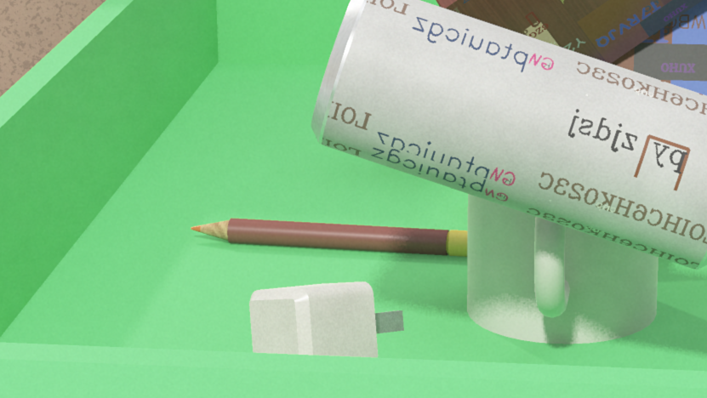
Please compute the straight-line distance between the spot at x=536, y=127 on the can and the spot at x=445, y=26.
4.3 cm

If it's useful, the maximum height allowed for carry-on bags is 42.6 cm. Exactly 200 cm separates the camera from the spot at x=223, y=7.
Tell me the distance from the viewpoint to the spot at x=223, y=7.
200 cm

